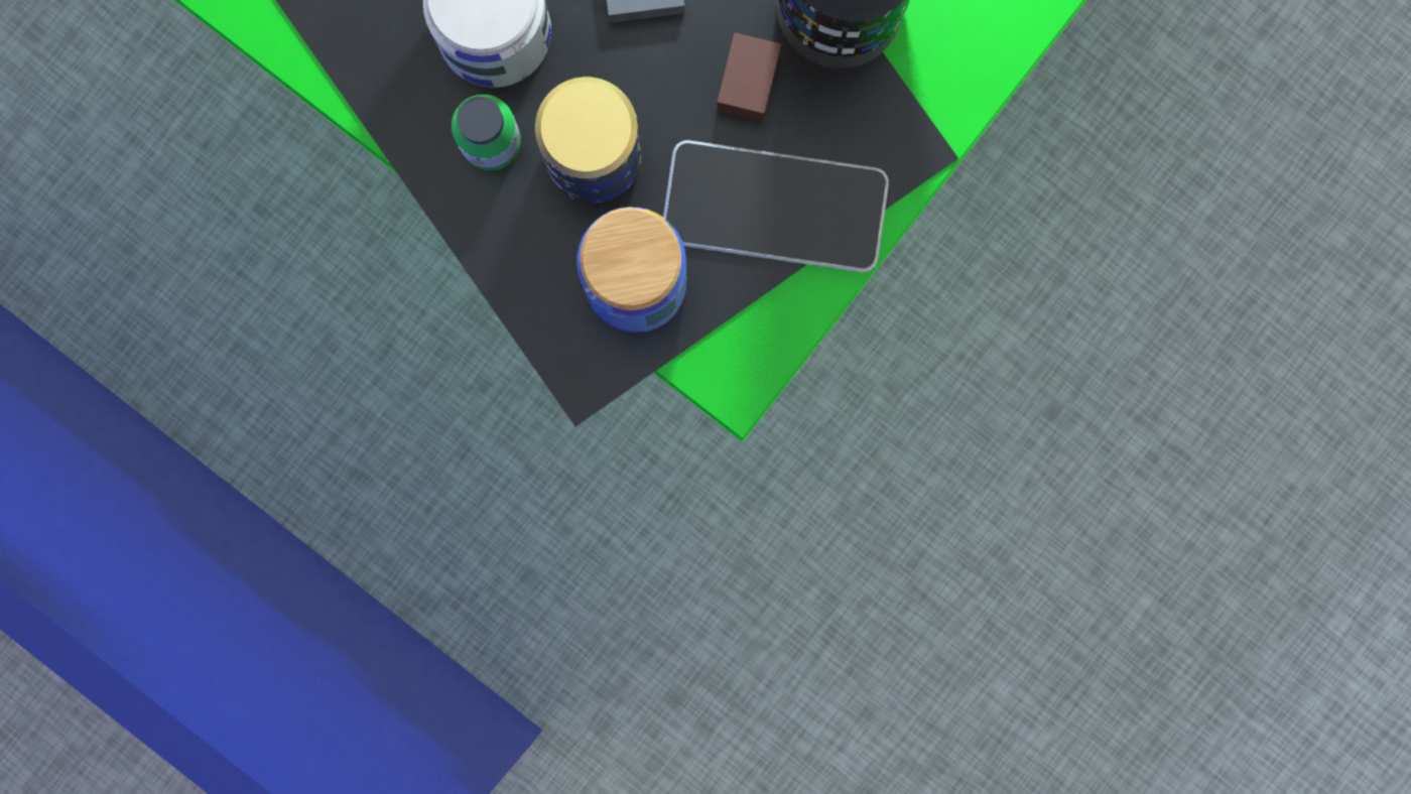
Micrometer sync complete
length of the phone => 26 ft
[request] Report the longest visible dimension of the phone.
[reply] About 0.5 ft, going by the photo. Is 26 ft a typo?
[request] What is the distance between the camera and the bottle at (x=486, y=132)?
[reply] about 5.4 ft
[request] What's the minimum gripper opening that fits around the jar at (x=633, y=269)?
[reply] about 0.2 ft
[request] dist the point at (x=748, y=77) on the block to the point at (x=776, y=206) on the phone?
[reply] about 0.3 ft
